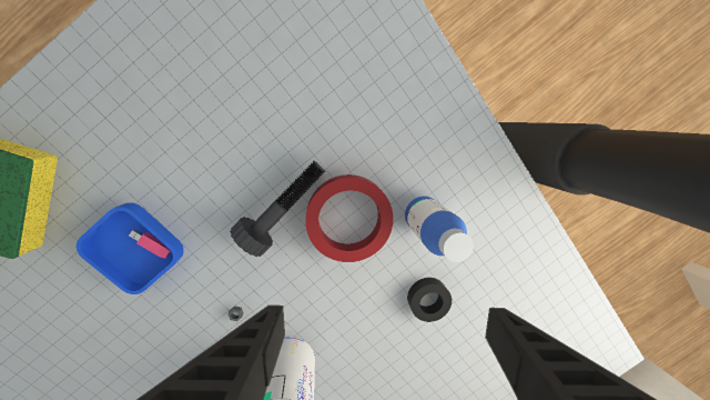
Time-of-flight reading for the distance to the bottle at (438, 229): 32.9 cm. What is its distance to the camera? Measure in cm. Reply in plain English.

The bottle at (438, 229) is at a depth of 32.9 cm.

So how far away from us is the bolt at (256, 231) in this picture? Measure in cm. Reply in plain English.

The depth of the bolt at (256, 231) is 37.1 cm.

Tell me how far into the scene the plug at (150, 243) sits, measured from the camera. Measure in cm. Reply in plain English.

The plug at (150, 243) has a depth from the camera of 38.2 cm.

